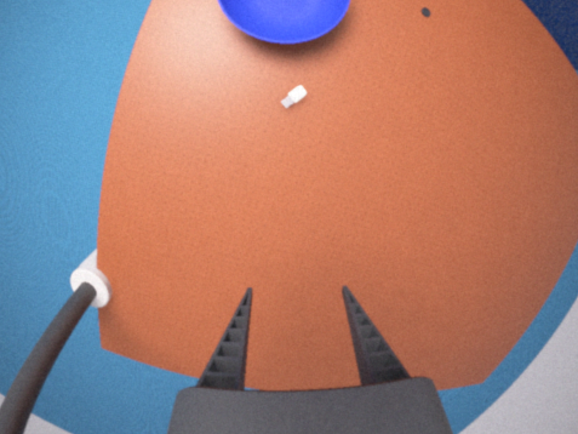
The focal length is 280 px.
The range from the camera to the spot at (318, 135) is 39.2 cm.
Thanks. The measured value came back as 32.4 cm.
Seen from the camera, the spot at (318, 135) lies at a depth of 32.4 cm.
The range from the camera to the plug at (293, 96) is 29.5 cm.
